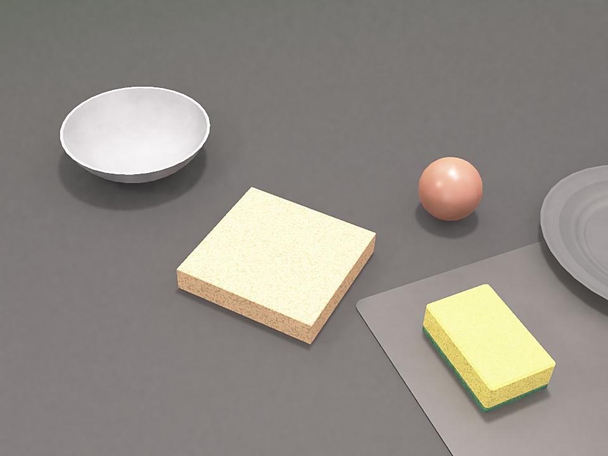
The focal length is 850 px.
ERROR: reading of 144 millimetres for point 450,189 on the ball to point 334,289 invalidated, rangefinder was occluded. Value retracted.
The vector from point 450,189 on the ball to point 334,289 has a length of 169 millimetres.
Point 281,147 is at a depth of 992 millimetres.
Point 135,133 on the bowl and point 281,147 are 172 millimetres apart.
